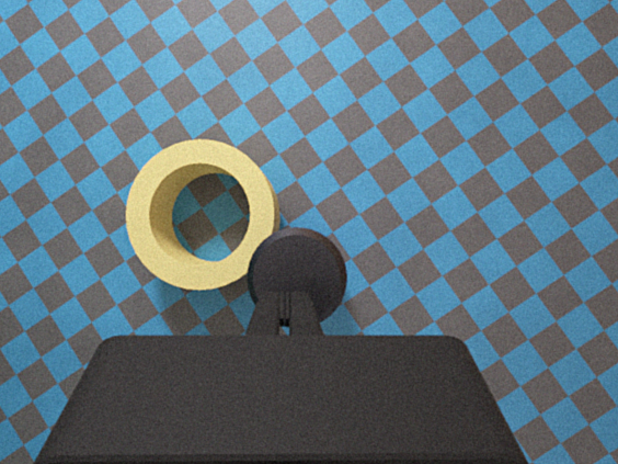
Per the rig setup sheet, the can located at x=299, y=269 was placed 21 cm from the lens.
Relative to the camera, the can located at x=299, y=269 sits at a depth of 21 cm.
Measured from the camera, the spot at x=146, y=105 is 34.6 cm away.
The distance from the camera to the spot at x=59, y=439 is 7.7 cm.
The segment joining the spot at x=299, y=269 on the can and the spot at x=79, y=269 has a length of 23.5 cm.
